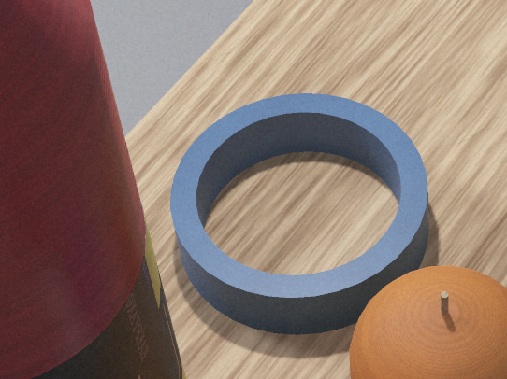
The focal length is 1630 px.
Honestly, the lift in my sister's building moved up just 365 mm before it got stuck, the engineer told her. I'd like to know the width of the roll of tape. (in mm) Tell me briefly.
I'd estimate 93 mm.
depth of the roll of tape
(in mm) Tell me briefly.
635 mm or so.
